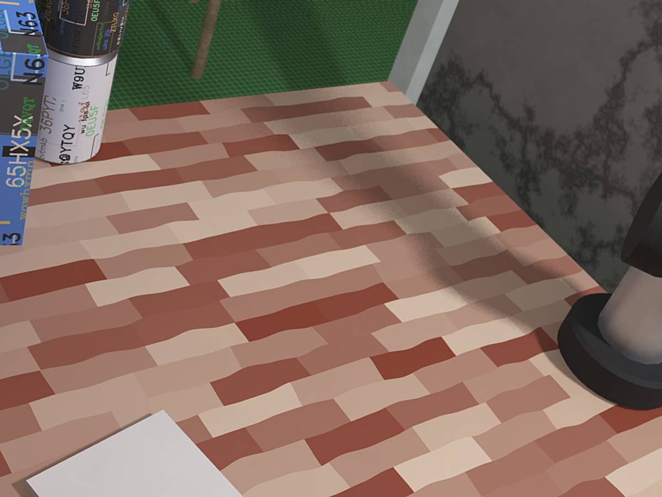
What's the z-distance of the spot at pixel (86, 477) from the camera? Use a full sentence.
The distance from the camera to the spot at pixel (86, 477) is 65.1 centimeters.
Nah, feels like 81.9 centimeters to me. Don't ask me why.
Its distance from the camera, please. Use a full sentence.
The camera sees the spot at pixel (86, 477) at a depth of 65.1 centimeters.
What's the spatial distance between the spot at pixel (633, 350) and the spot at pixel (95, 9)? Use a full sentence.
As the crow flies, the spot at pixel (633, 350) to the spot at pixel (95, 9) is 52.6 centimeters.
